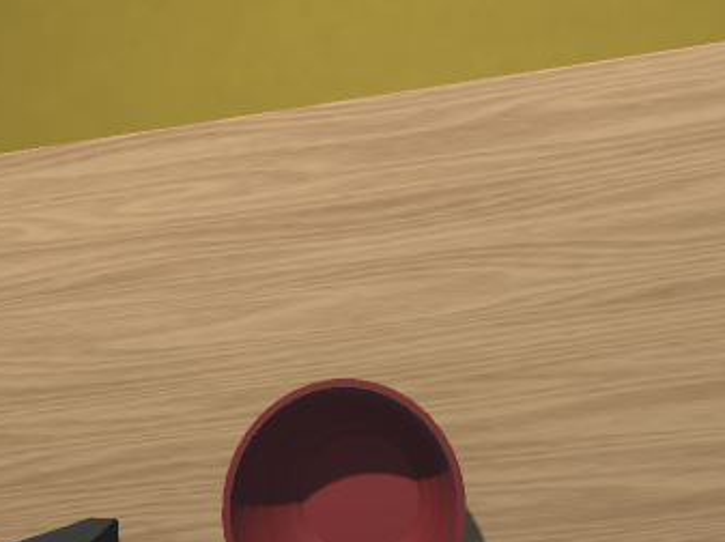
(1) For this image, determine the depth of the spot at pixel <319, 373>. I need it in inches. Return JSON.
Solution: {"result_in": 13.5}
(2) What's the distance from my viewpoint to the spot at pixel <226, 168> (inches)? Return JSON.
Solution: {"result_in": 14.4}
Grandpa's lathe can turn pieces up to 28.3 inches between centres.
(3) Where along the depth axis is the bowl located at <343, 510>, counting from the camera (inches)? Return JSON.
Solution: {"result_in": 13}
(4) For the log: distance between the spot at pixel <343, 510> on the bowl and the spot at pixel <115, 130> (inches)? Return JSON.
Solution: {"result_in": 48.2}
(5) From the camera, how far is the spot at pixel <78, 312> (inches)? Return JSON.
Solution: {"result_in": 14.6}
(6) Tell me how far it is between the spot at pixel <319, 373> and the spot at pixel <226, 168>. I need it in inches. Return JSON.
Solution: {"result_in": 3.9}
